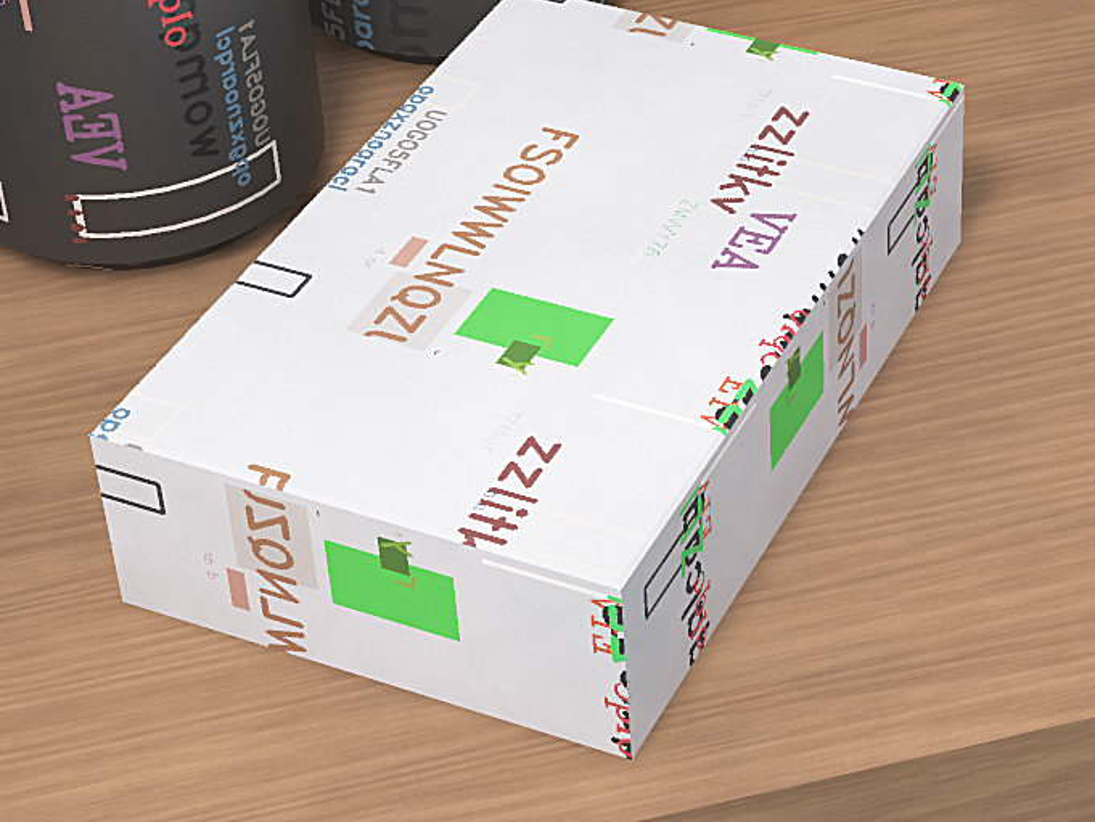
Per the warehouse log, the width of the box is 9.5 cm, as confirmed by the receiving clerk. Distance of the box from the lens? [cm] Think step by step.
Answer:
Physical size ≈ 9.5 cm (as stated)
Opposite edges: (315, 198), (793, 501)
Size in the image = sqrt((793 - 315)^2 + (501 - 198)^2) = 566 px
Focal length ≈ 2960 px
Depth = focal length * physical size / size in the image = 2960 * 9.5 / 566 = 49.7 cm
